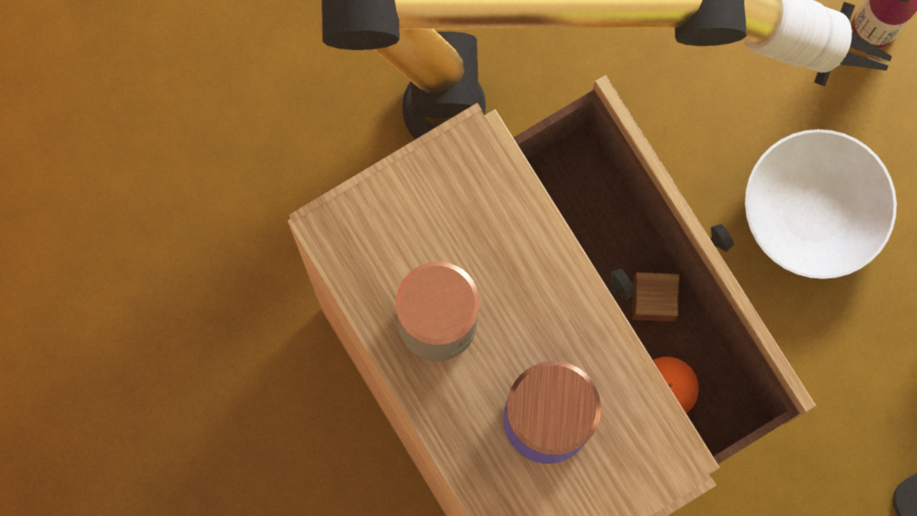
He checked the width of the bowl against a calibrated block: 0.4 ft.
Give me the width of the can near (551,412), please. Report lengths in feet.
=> 0.2 ft
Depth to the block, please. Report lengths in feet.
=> 5.2 ft
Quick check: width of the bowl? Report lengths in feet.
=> 0.4 ft
